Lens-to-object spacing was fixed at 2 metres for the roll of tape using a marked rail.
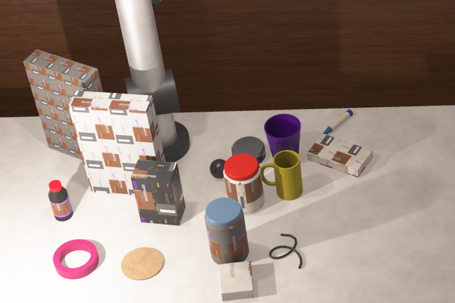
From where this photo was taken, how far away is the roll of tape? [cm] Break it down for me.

Distance ≈ 200.0 cm (from the question)
There's nothing to calculate: the depth is 200.0 cm.
